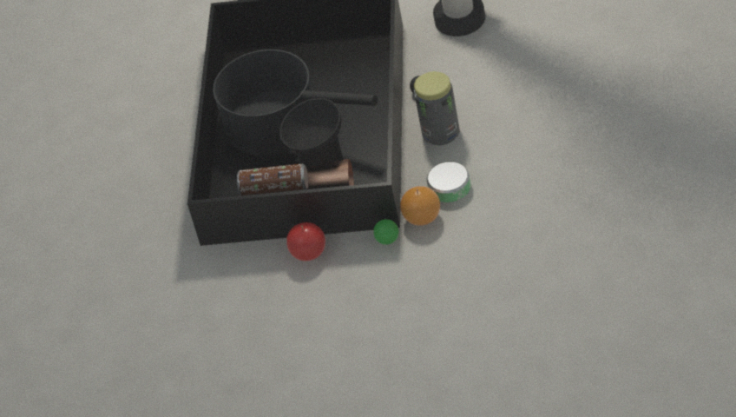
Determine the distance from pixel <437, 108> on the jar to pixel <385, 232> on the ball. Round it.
~0.3 metres.
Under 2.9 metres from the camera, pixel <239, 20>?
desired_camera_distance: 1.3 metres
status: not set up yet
No.
